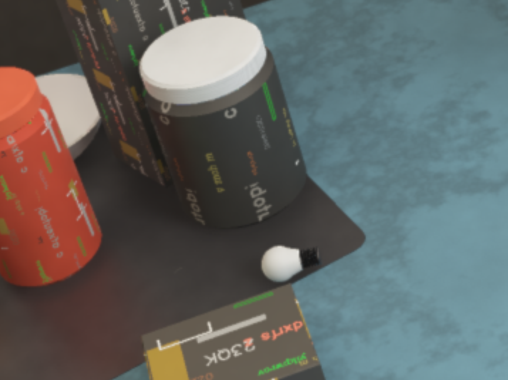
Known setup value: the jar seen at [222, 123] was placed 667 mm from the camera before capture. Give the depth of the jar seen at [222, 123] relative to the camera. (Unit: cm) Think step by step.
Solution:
Depth = 66.7 cm (as stated)
There's nothing to calculate: the depth is 66.7 cm.
